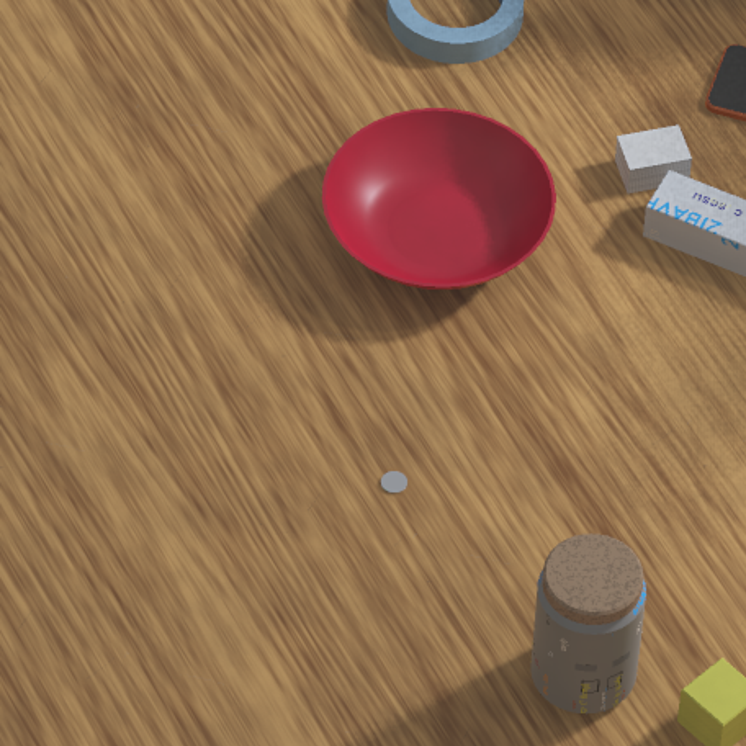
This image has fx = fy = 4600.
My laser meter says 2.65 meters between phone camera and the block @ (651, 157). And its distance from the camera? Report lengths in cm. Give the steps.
Distance from the camera ≈ 265.0 cm (as stated)
There's nothing to calculate: the depth is 265.0 cm.
